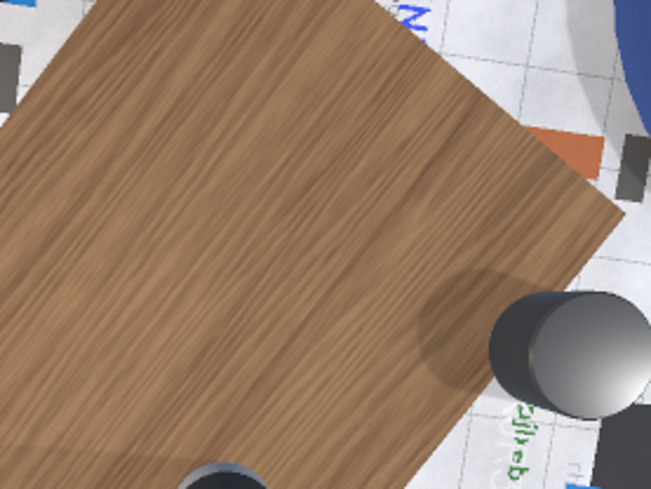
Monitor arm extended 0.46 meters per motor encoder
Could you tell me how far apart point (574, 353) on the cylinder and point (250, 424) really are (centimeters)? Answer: approx. 12.9 cm
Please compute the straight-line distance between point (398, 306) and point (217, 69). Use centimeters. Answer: approx. 12.5 cm
